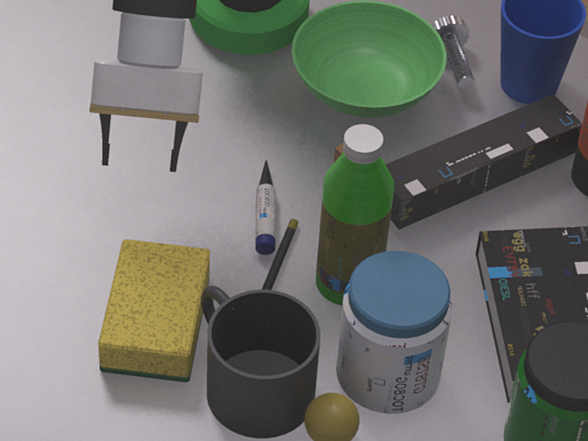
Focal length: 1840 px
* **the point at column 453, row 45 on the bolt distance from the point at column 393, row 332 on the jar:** 1.4 feet.
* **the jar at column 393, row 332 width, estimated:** 0.3 feet.
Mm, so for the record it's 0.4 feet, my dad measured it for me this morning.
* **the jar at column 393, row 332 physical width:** 0.4 feet.
